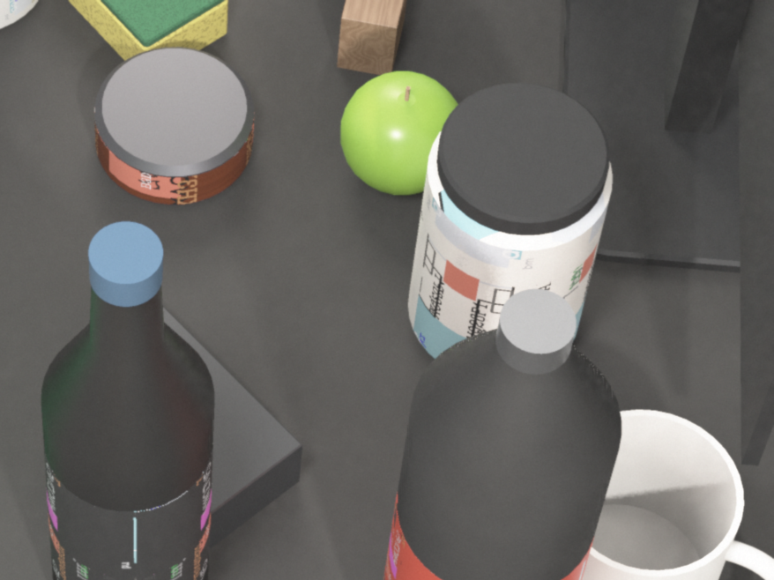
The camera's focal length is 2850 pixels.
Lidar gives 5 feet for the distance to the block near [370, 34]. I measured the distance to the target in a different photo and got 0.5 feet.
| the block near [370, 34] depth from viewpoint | 5 feet. |
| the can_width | 0.3 feet. |
